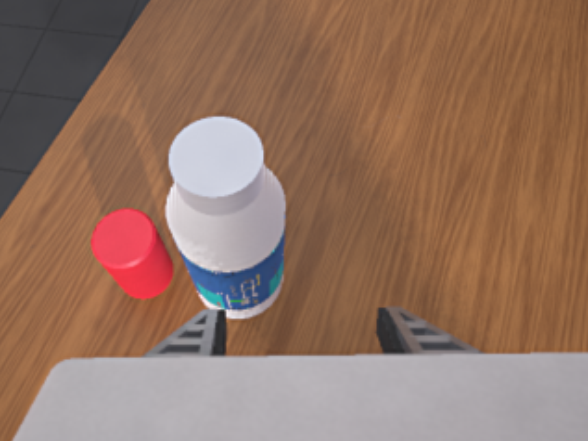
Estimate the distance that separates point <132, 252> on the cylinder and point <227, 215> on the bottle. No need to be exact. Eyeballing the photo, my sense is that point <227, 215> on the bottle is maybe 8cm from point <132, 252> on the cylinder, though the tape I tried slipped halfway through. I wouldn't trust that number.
approx. 7cm
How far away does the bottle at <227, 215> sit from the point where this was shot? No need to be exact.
approx. 17cm
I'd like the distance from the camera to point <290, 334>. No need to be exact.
approx. 25cm
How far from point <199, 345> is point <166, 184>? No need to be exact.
approx. 19cm
